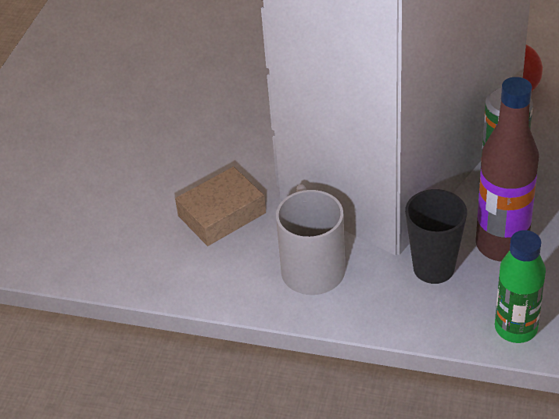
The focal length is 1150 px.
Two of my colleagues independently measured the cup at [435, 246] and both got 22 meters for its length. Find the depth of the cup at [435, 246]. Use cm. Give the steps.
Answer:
22 meters can't be right, so I'll go by the picture.
Real size ≈ 10.1 cm
Opposite edges: (421, 279), (440, 190)
Size in the image = √((440 − 421)² + (279 − 190)²) = 91 px
Distance from the camera = focal length × real size ÷ size in the image = 1150 × 10.1 ÷ 91 = 127.6 cm
